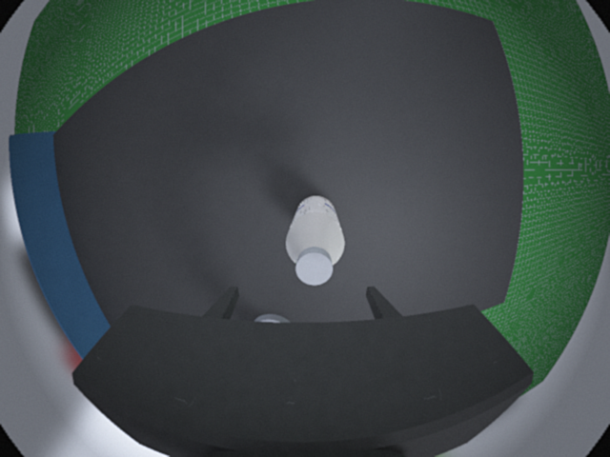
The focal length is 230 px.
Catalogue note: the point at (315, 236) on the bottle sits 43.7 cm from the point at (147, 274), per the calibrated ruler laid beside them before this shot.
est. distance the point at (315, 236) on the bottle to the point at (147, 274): 43.7 cm
